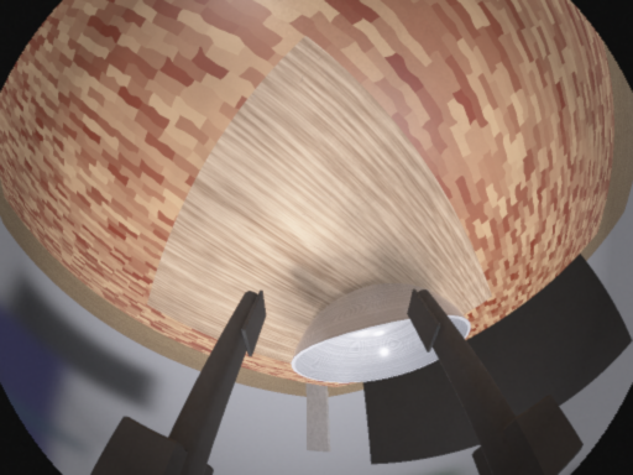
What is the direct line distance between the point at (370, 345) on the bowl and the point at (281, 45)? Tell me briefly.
Close to 32.6 centimetres.
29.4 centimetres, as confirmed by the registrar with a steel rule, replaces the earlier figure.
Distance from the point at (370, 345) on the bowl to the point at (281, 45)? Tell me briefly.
The stated value is 29.4 centimetres.
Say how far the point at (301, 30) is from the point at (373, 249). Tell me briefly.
Straight line: 15.3 centimetres.
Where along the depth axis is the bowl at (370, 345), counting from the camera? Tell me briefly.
The camera is 24 centimetres from the bowl at (370, 345).
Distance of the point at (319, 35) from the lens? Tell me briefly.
7.4 centimetres from the camera.
